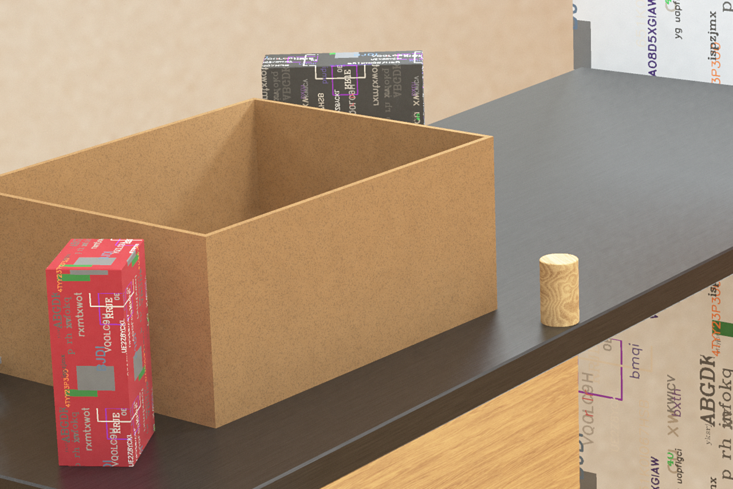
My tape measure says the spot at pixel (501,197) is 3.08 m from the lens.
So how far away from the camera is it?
3.08 m
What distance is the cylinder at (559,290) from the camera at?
2.63 m
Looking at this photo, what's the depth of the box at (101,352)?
2.3 m
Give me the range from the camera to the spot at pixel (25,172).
2.6 m
